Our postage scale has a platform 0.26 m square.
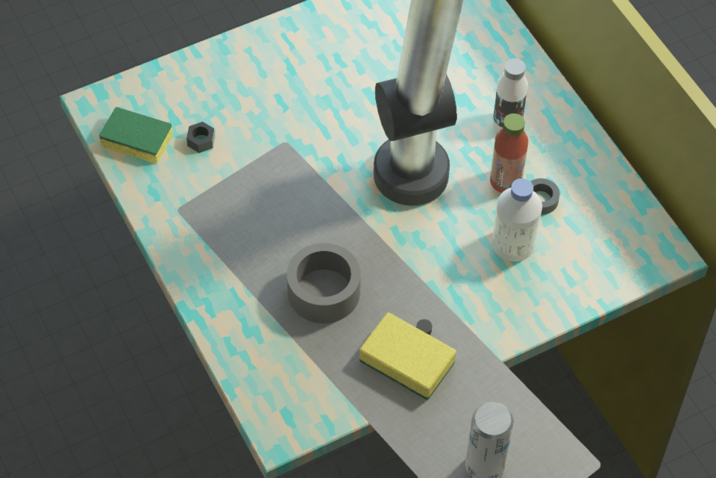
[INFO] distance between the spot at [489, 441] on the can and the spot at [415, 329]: 0.25 m
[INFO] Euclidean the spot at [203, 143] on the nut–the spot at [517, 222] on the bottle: 0.49 m
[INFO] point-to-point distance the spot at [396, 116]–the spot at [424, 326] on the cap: 0.29 m
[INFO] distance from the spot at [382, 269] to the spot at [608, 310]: 0.32 m
